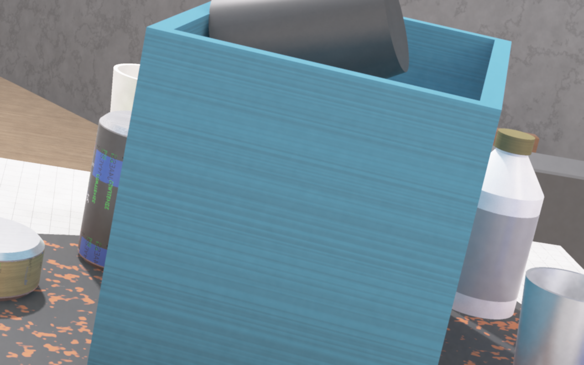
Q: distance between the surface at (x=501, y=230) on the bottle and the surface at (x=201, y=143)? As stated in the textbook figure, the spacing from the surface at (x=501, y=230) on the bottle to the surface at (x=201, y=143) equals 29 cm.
29 cm
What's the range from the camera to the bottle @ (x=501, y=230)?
82.1 cm
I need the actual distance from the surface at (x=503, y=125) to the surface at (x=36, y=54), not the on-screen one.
168.8 cm
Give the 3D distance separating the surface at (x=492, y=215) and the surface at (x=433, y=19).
213 cm
